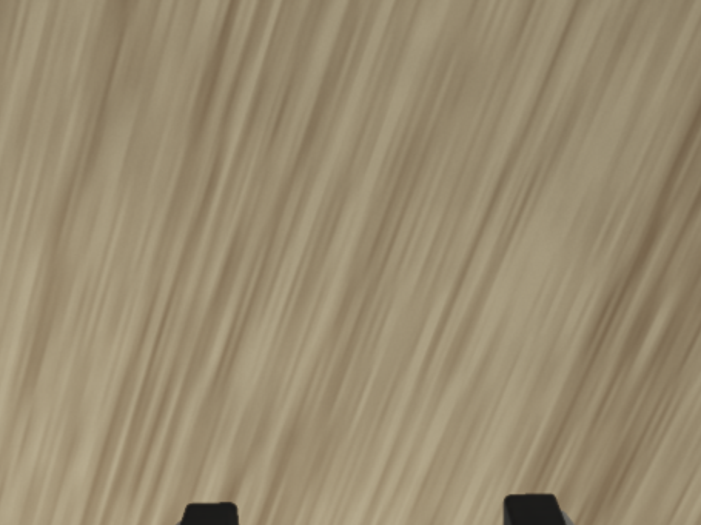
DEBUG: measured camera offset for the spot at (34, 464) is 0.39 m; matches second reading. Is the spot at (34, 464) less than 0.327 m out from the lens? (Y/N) N
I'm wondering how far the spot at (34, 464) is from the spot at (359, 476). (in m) about 0.15 m
